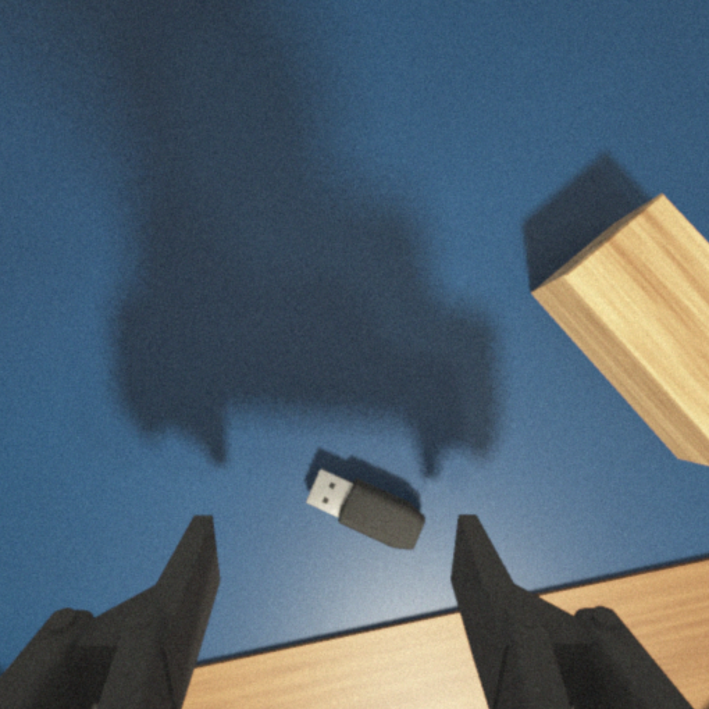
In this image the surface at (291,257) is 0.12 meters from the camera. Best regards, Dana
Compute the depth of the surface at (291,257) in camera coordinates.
0.12 meters
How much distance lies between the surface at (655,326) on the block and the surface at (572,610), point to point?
roughly 0.07 meters
